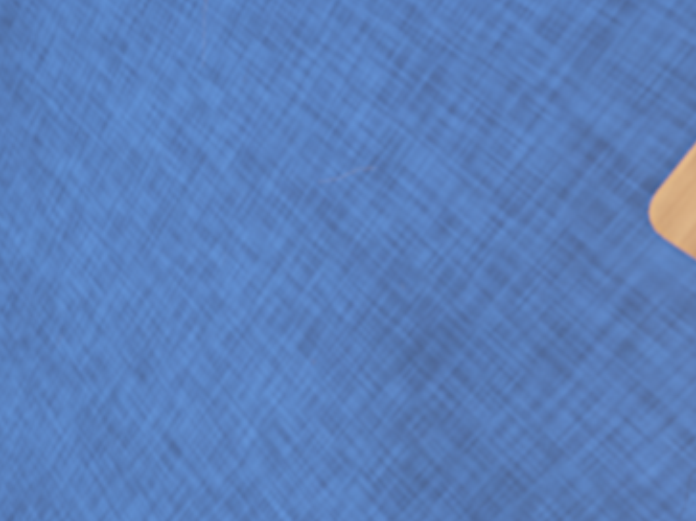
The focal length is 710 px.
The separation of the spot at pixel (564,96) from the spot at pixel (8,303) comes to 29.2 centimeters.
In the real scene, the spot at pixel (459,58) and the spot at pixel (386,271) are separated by 7.6 centimeters, point to point.
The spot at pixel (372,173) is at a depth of 25.2 centimeters.
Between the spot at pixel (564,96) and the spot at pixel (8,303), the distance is 29.2 centimeters.
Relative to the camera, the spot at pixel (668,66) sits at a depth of 20.3 centimeters.
